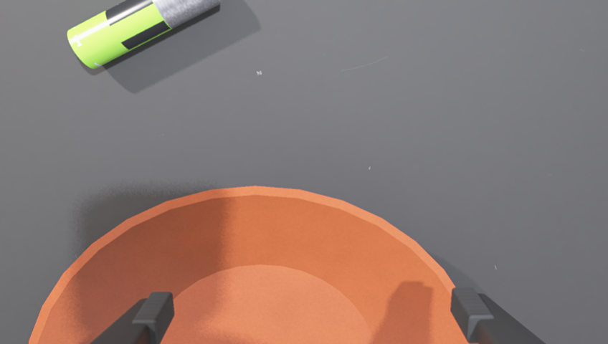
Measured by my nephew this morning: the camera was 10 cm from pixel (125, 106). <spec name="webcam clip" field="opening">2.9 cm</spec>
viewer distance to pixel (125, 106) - 10 cm.
